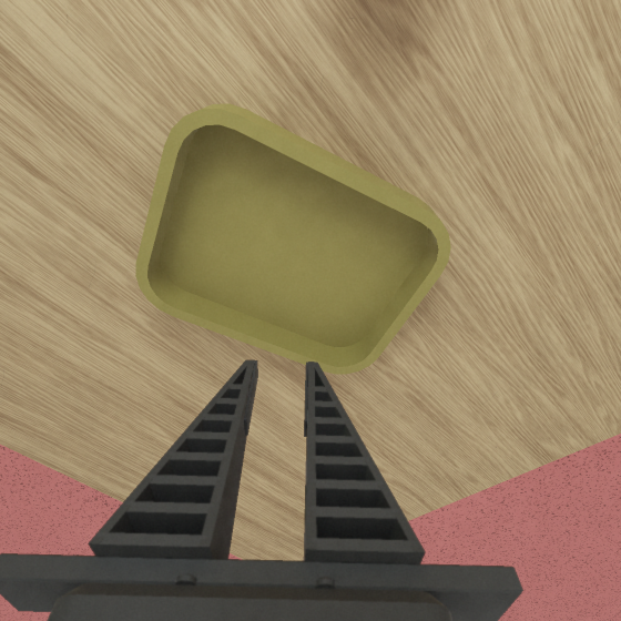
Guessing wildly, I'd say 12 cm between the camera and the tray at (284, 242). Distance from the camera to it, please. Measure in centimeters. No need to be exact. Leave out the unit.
26
